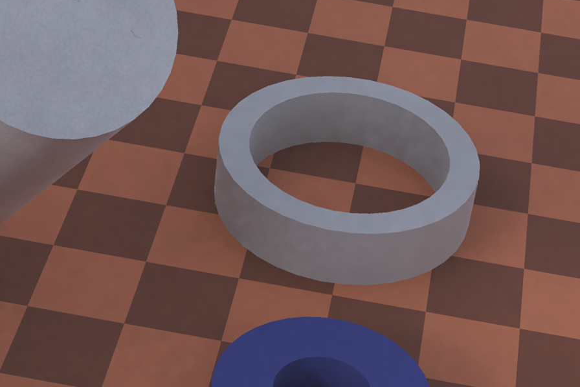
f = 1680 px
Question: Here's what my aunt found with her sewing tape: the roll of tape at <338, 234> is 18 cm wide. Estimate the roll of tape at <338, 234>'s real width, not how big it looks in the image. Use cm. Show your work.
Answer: Actual span ≈ 18.0 cm (given)
So the width is 18.0 cm.
